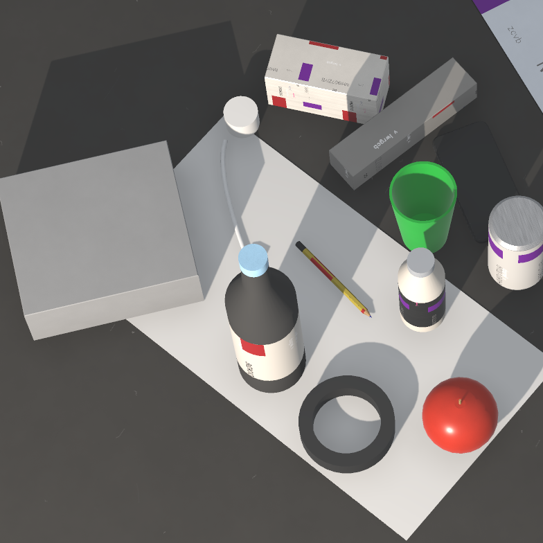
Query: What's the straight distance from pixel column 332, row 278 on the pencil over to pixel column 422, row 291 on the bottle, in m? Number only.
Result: 0.16
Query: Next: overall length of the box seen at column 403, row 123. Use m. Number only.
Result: 0.19
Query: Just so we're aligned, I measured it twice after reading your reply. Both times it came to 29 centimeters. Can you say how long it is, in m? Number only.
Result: 0.29
